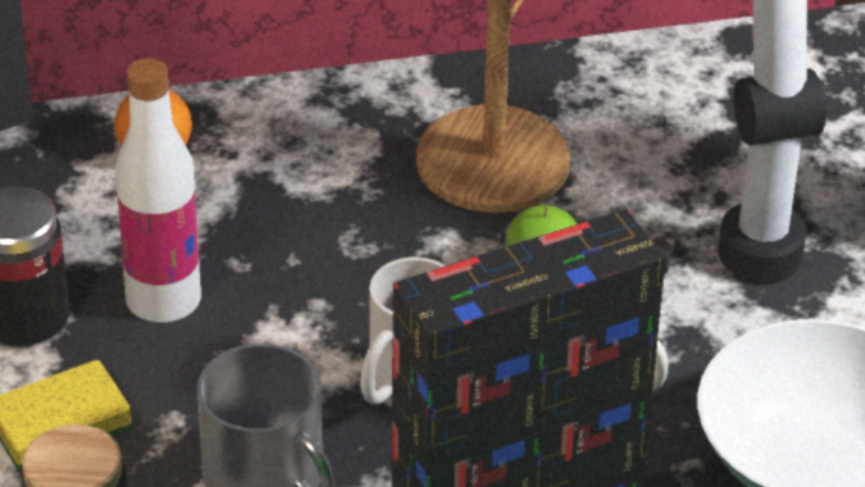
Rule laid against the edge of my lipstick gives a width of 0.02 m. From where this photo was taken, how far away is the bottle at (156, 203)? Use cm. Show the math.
True span ≈ 5.8 cm
Endpoints: (118, 192), (194, 187)
Span in the image = √((194 - 118)² + (192 - 187)²) = 76 px
Focal length ≈ 2760 px
Depth = focal length × true span / span in the image = 2760 × 5.8 / 76 = 210.6 cm
